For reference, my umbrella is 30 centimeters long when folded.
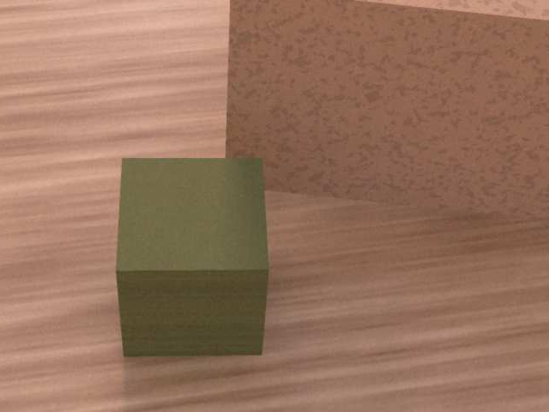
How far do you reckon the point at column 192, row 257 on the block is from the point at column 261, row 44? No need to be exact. 6 centimeters.
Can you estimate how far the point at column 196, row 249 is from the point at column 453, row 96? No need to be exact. 8 centimeters.
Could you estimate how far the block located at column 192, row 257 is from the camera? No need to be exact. 27 centimeters.
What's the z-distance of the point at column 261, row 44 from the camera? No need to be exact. 29 centimeters.
